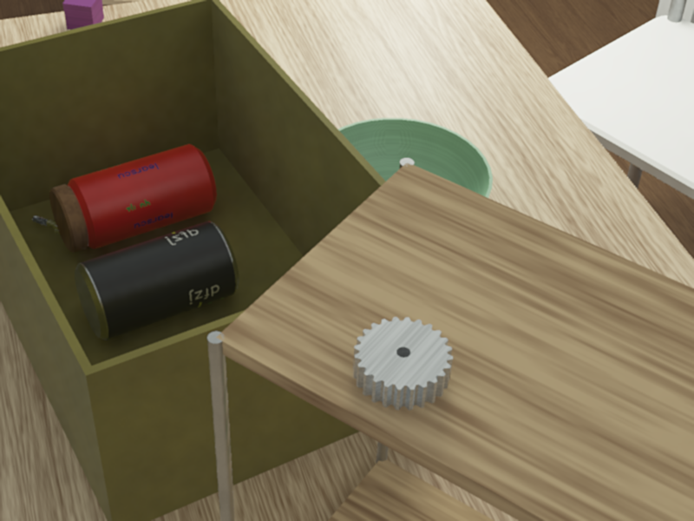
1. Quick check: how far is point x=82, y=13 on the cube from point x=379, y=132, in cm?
Close to 40 centimeters.
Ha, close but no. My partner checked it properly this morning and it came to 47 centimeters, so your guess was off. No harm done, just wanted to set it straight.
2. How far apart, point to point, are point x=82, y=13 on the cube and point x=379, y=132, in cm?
No need to estimate: it's 47 centimeters.
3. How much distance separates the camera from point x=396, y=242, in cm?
73 centimeters.
